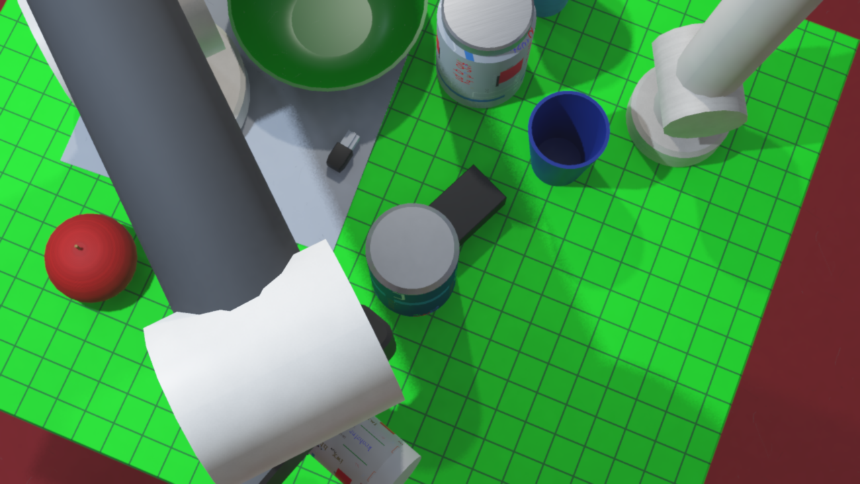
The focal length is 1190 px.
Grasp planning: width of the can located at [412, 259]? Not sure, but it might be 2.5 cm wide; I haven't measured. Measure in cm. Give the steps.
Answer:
Depth ≈ 92.6 cm
Edges: (367, 259), (457, 259)
Size in the image = 457 - 367 = 90 px
Physical size = depth · size in the image / focal length = 92.6 · 90 / 1190 = 7.0 cm
